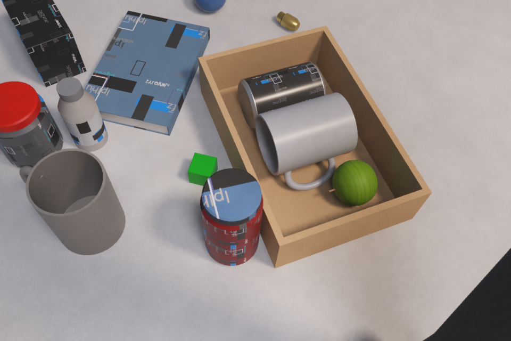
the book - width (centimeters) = 14.6
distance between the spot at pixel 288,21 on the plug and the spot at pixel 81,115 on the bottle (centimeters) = 37.8
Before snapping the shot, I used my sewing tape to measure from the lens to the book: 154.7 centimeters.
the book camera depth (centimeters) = 154.7
